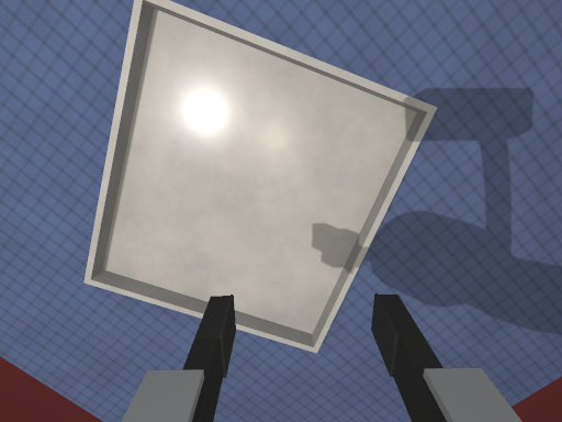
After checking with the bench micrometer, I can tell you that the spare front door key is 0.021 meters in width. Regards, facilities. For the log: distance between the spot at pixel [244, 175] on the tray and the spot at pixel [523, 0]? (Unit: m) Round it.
0.31
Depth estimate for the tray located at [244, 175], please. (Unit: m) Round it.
0.33
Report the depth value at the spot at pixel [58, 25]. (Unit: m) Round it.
0.29
